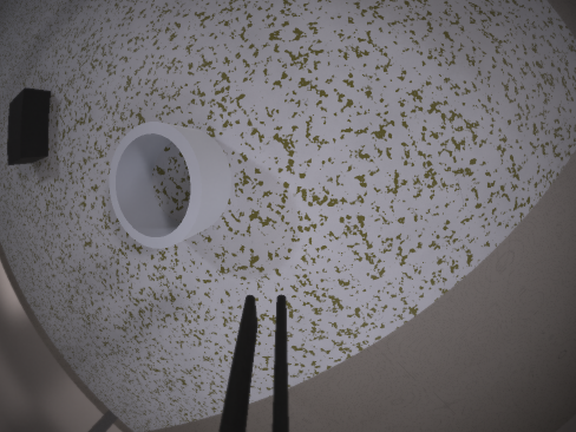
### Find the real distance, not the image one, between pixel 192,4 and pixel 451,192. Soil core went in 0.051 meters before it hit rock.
Around 0.289 meters

